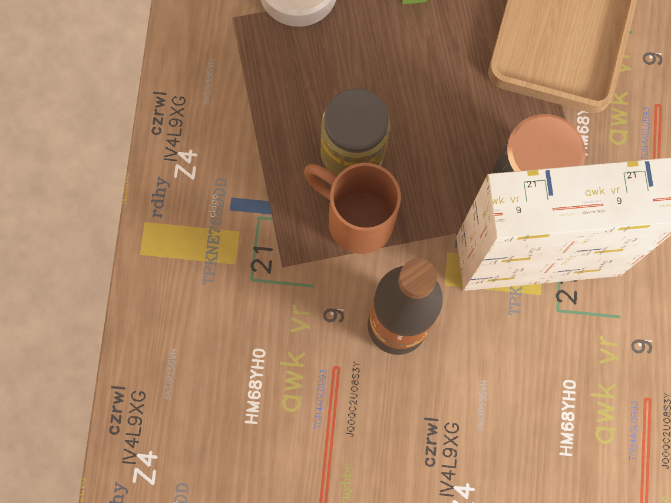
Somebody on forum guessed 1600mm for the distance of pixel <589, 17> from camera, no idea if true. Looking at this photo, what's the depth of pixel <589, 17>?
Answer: 1251mm.
